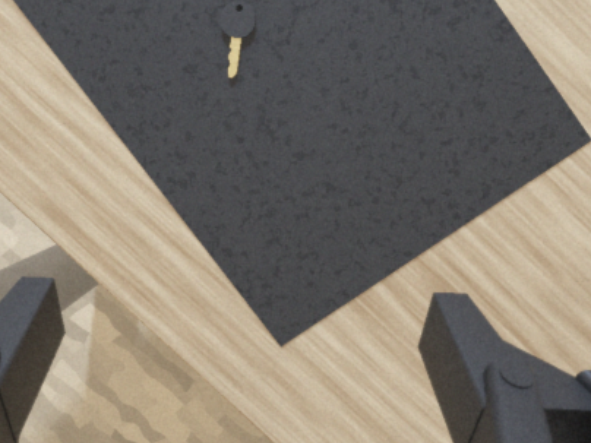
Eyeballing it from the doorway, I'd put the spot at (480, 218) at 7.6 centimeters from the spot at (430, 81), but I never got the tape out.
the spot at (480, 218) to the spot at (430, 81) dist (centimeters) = 8.9
